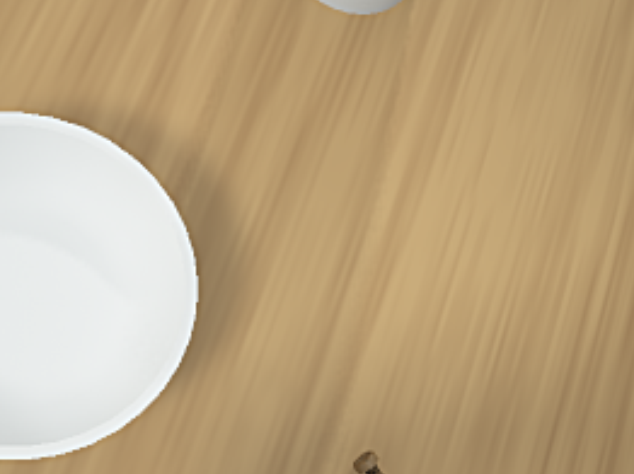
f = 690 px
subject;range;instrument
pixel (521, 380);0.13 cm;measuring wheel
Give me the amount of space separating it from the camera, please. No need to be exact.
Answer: Roughly 22 cm. The 0.13 cm figure must have the wrong number or unit.
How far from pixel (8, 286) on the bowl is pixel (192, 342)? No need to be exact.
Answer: About 5 cm
